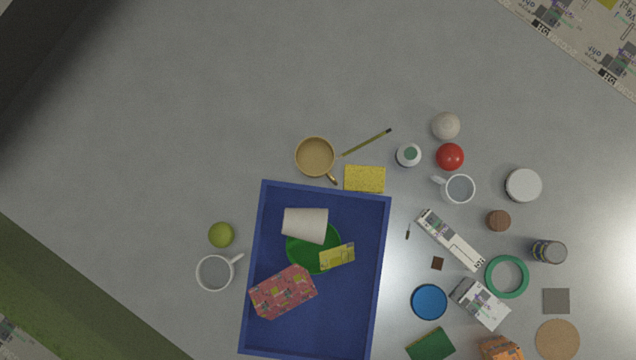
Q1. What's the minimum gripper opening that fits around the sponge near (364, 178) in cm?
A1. 6 centimeters

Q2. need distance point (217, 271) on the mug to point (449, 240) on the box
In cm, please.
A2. 55 centimeters

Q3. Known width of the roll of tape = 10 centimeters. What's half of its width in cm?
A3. 5 centimeters

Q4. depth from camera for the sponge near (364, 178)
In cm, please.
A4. 203 centimeters

